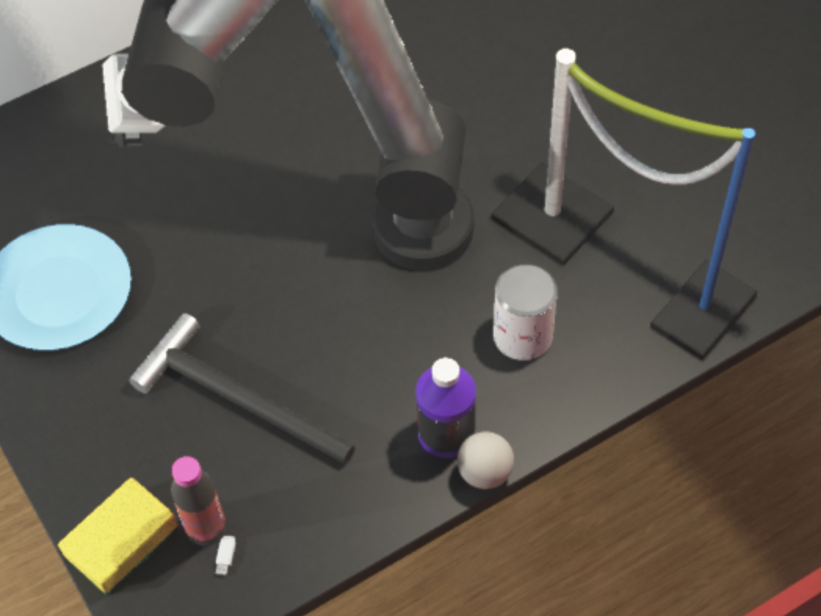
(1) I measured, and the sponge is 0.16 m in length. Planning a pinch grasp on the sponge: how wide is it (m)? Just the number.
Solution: 0.11
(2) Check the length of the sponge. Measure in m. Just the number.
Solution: 0.16
